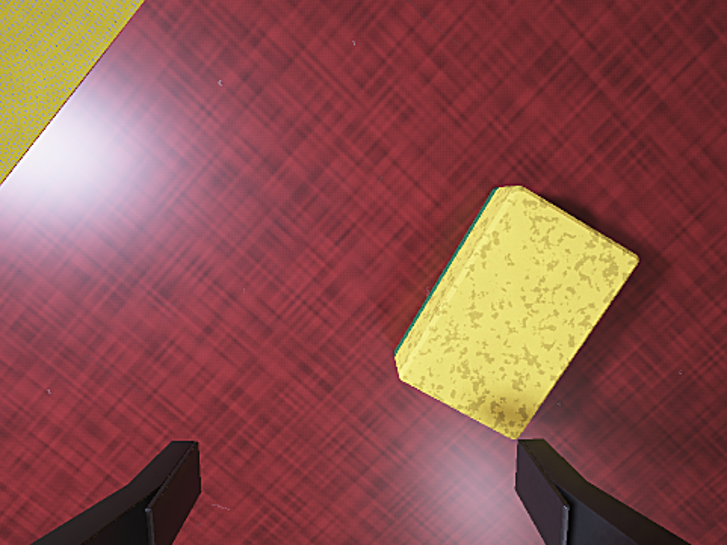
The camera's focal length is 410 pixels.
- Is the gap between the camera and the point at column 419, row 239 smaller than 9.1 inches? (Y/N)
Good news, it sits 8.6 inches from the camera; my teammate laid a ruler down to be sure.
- Y
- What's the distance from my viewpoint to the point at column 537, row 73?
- 8 inches
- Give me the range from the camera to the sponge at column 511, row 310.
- 7.6 inches
